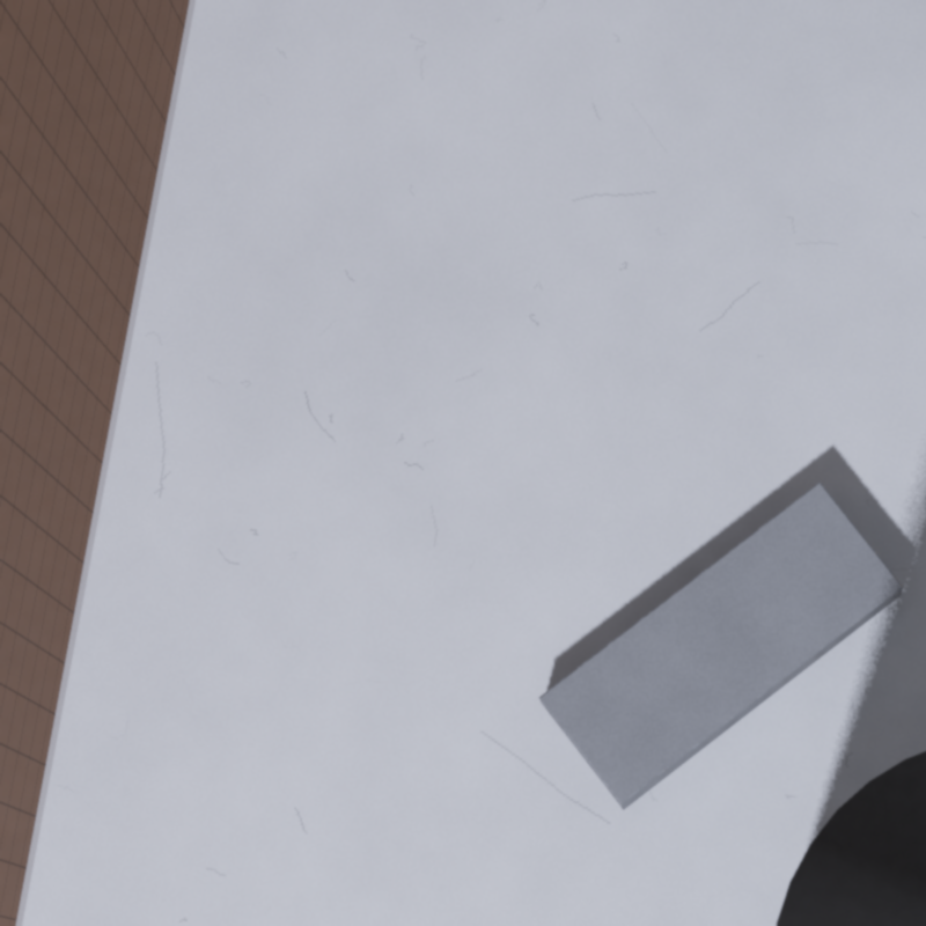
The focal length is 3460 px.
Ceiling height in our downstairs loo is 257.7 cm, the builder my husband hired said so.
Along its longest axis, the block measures 8.7 cm.
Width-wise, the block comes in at 3.4 cm.
